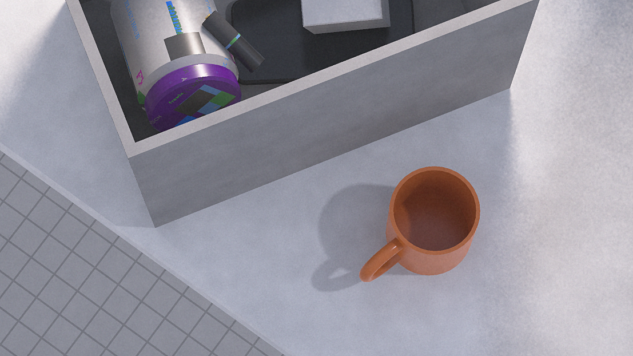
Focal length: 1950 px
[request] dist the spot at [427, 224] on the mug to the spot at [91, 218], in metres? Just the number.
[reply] 0.86
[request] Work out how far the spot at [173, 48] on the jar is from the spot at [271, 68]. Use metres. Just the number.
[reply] 0.17
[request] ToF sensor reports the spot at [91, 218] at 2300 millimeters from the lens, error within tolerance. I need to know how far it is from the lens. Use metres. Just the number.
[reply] 2.3
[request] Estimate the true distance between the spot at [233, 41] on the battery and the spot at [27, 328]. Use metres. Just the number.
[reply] 0.96
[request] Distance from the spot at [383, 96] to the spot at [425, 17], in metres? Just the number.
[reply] 0.16
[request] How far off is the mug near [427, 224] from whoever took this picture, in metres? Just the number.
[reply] 1.51
